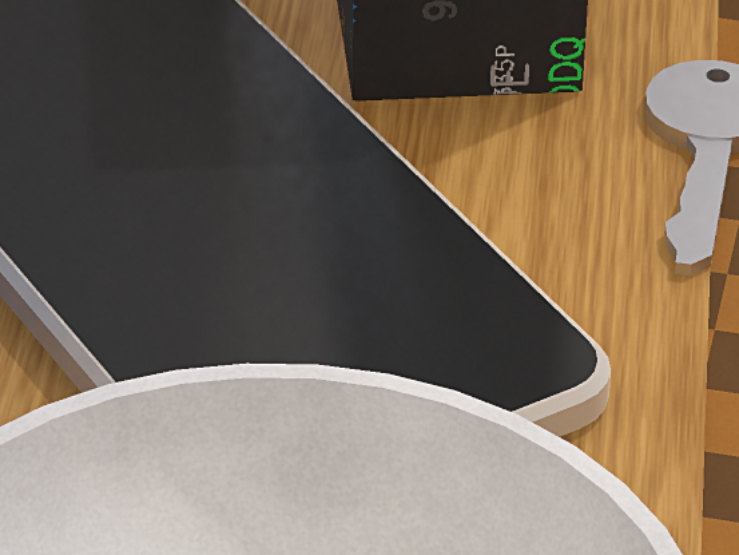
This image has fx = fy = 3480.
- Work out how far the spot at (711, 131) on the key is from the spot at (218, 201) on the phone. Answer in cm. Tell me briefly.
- About 8.4 centimetres.
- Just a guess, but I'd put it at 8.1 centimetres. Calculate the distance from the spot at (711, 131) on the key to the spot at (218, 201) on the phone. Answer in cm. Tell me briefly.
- They're about 8.4 centimetres apart.
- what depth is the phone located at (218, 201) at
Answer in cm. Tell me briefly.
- Somewhere near 54.5 centimetres.
